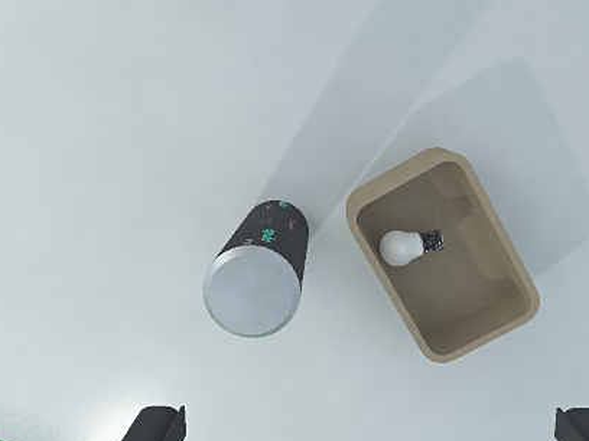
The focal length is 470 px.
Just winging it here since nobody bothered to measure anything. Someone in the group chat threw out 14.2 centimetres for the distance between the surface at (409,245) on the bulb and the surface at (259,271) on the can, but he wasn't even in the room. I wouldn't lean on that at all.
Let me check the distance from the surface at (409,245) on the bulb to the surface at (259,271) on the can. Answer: 14.6 centimetres
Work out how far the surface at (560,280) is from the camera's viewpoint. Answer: 37.9 centimetres
